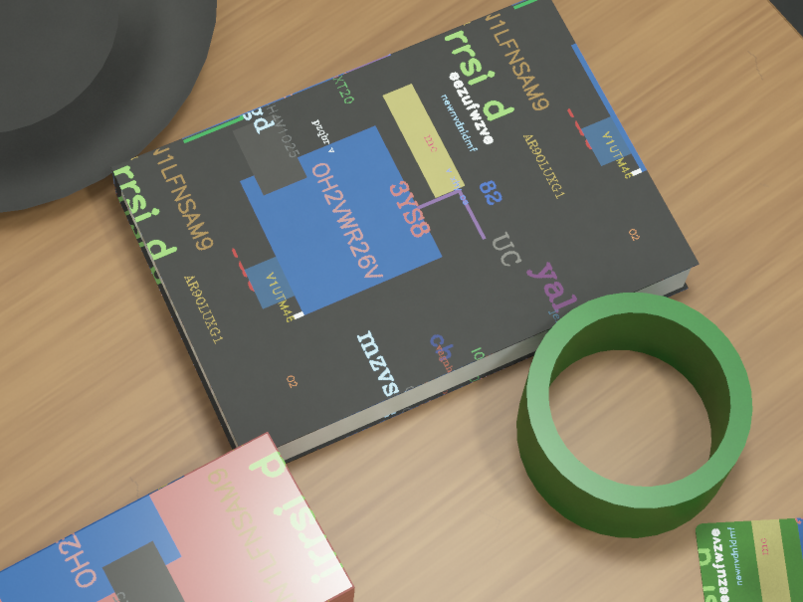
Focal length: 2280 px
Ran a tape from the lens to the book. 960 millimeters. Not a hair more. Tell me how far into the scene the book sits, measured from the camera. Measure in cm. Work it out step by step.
Distance = 96.0 cm (from the question)
So the depth is 96.0 cm.
